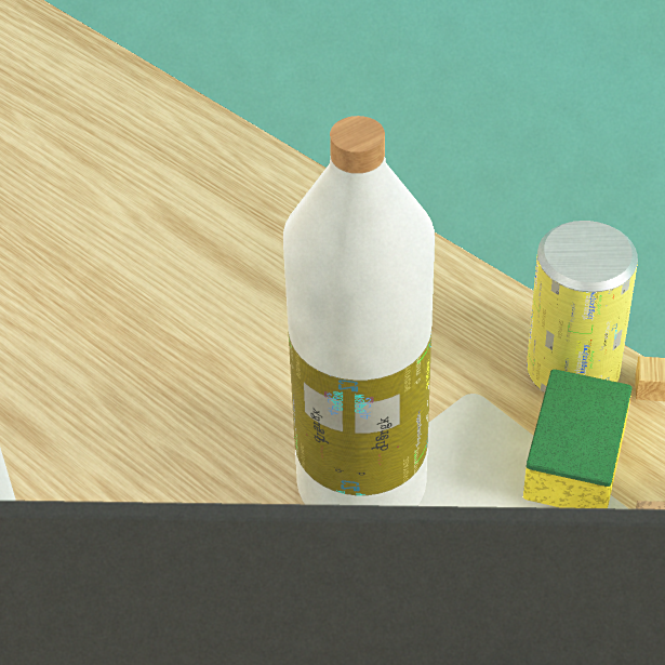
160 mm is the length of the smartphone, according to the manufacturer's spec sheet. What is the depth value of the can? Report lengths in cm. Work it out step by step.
Actual size ≈ 6.4 cm
Edge pixels: (532, 303), (628, 312)
Size in the image = √((628 - 532)² + (312 - 303)²) = 96 px
Focal length ≈ 1650 px
Depth = focal length · actual size / size in the image = 1650 · 6.4 / 96 = 110.0 cm
